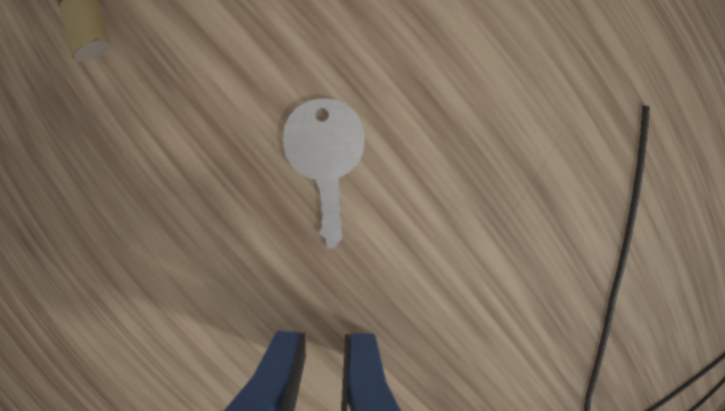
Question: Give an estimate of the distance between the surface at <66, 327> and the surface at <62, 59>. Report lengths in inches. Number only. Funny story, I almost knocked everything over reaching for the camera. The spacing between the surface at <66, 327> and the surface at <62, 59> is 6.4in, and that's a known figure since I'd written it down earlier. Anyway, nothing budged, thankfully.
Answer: 6.4

